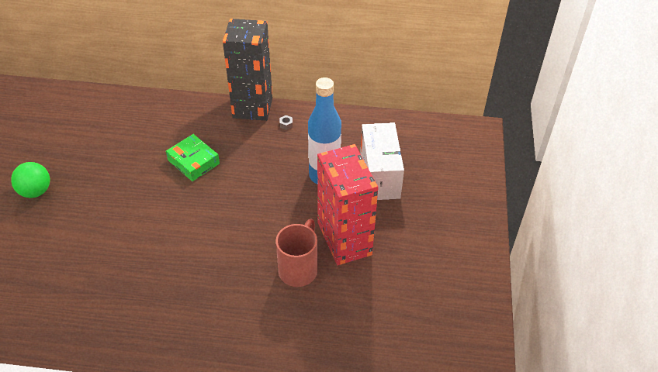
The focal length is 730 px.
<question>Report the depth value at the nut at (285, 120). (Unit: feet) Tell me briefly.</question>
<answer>Roughly 5 ft from the viewpoint.</answer>
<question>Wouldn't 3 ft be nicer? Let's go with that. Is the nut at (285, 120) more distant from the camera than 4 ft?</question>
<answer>yes</answer>
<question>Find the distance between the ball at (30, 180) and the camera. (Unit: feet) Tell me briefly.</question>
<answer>About 4 ft.</answer>
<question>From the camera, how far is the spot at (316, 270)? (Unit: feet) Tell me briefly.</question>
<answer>I'd estimate 4 ft.</answer>
